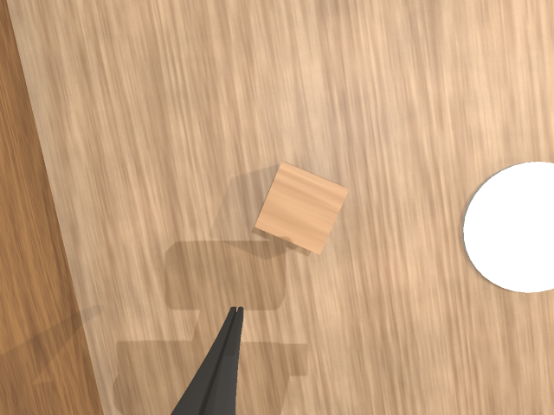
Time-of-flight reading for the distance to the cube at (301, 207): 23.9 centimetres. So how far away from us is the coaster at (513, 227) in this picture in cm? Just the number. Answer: 27.4
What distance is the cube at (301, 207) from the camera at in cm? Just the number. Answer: 23.9
